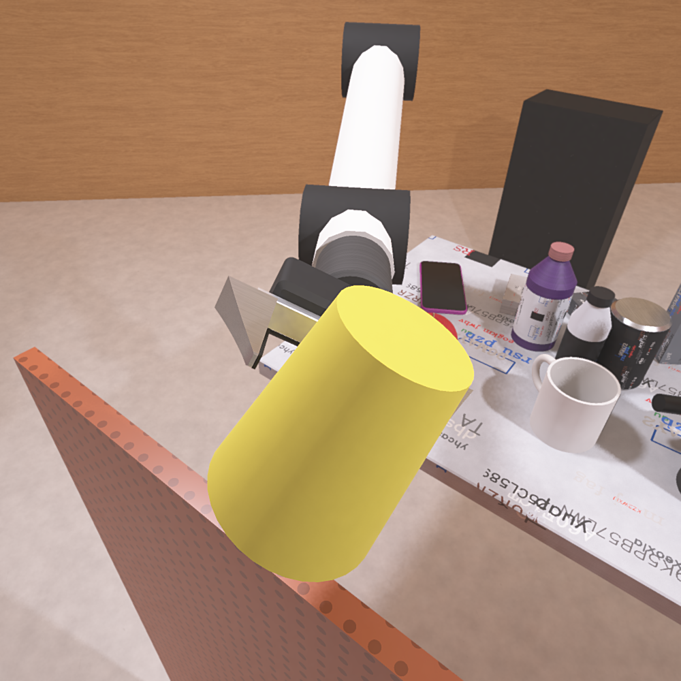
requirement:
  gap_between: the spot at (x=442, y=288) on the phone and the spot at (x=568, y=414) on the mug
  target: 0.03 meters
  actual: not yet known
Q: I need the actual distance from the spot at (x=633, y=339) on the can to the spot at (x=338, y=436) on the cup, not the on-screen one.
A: 0.6 meters
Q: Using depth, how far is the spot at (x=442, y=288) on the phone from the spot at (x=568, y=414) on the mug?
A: 0.35 meters
